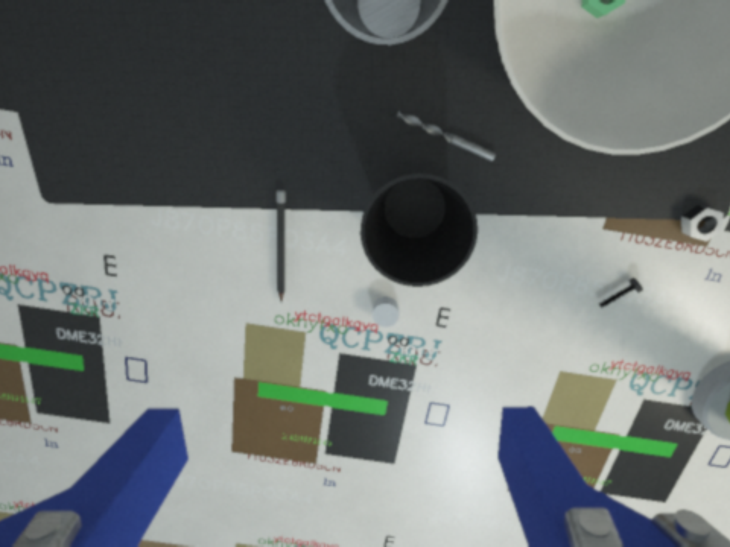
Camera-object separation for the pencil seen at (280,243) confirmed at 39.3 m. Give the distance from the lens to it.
Roughly 39.3 cm. The 39.3 m figure must have the wrong number or unit.

